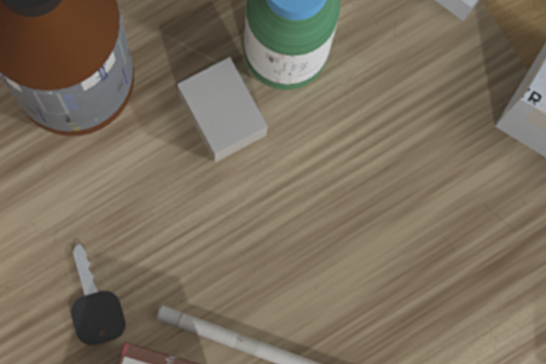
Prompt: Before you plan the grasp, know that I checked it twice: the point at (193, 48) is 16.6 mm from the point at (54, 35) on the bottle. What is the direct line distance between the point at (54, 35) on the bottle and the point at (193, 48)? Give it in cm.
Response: Roughly 16.6 cm. The 16.6 mm figure must have the wrong number or unit.

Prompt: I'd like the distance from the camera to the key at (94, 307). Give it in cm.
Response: around 75.8 cm

